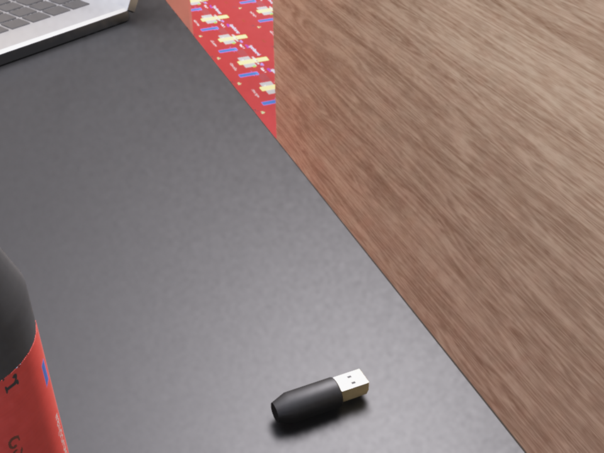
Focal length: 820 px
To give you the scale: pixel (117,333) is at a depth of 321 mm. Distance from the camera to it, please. 321 mm
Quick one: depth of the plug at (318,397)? 280 mm
